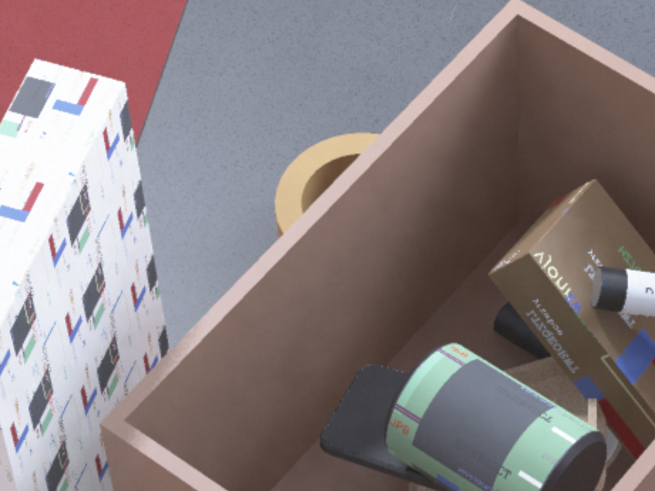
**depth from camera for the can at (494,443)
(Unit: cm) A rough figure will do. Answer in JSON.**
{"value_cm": 177}

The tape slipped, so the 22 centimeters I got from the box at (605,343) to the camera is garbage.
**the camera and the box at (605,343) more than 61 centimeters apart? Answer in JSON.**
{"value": true}

